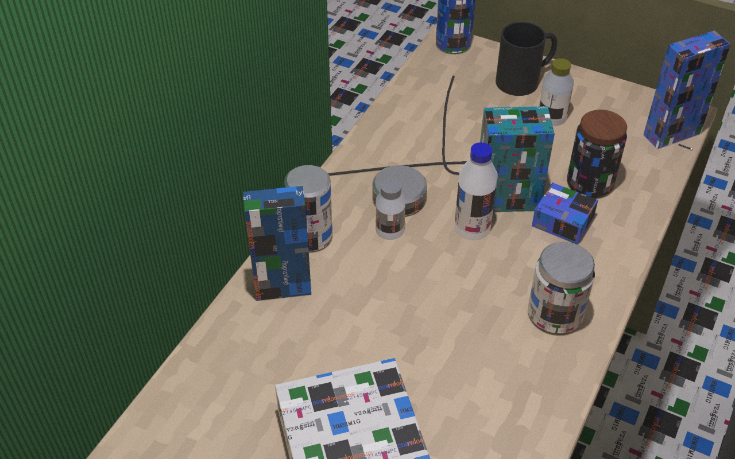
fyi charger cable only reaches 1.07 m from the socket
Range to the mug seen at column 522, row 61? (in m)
1.64 m
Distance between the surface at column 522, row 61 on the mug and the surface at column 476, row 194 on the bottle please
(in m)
0.36 m
